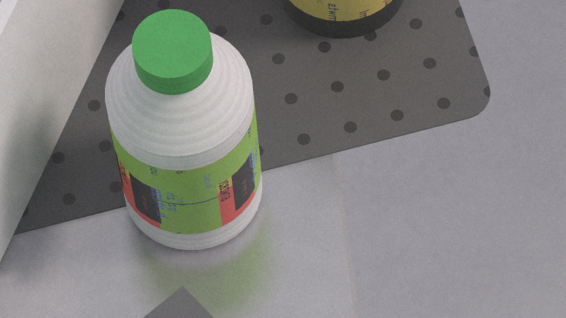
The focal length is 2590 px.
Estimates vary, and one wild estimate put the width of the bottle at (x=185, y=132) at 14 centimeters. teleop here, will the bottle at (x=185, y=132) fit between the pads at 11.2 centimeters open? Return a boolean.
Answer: True
